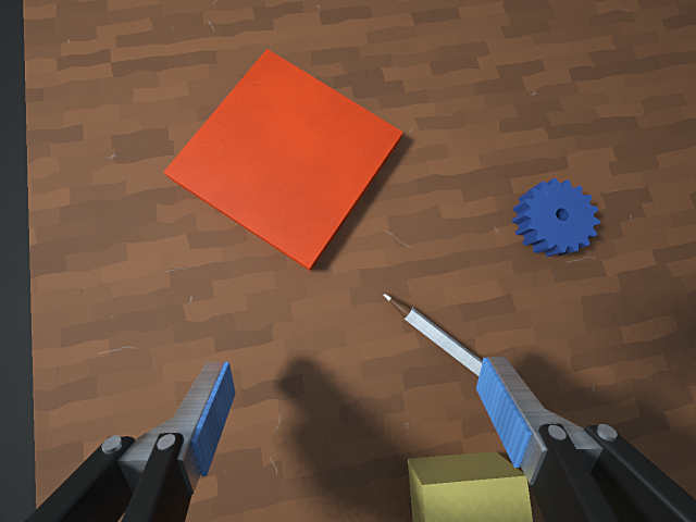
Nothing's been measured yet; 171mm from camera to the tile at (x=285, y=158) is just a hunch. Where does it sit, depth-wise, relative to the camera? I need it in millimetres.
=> 167mm.
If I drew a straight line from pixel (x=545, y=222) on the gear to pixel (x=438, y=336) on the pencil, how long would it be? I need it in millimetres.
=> 79mm.
